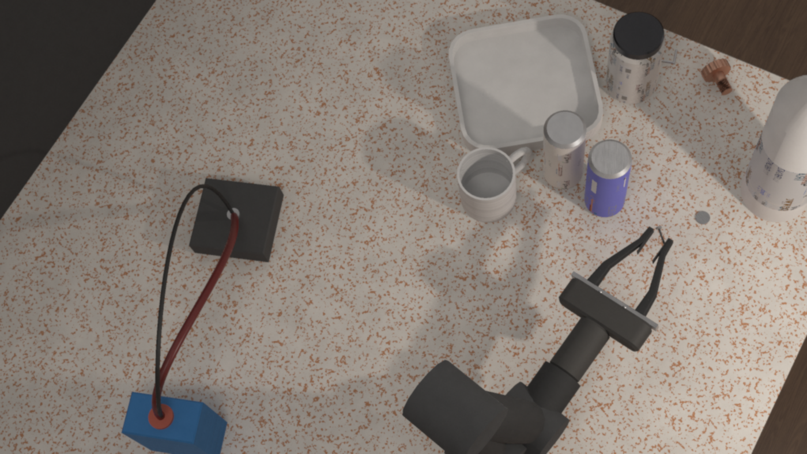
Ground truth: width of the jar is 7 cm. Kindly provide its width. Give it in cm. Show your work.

True span ≈ 7.0 cm (as stated)
So the width is 7.0 cm.
